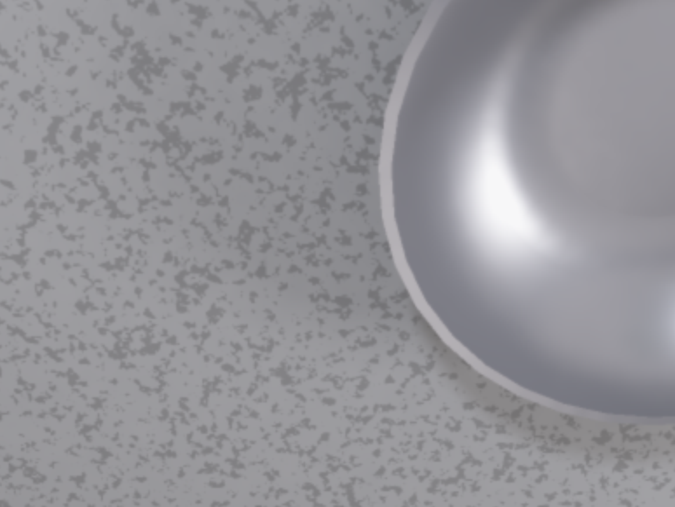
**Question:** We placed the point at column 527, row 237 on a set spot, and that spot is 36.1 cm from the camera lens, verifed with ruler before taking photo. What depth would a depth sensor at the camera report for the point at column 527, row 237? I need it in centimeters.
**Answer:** 36.1 cm

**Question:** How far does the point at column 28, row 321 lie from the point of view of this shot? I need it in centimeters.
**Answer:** roughly 40.1 cm

